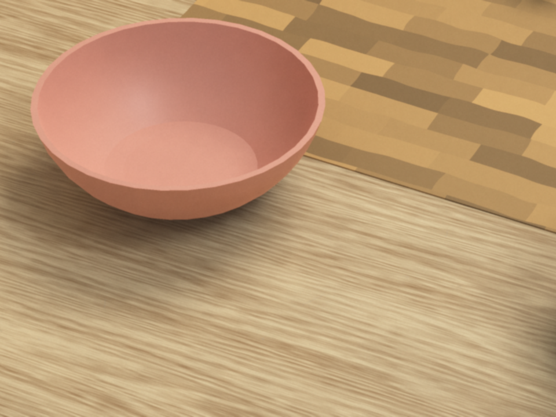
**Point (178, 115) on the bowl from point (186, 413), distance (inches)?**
7.5

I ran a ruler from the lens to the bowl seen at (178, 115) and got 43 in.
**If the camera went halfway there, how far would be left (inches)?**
21.5

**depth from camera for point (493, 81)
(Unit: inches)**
44.2

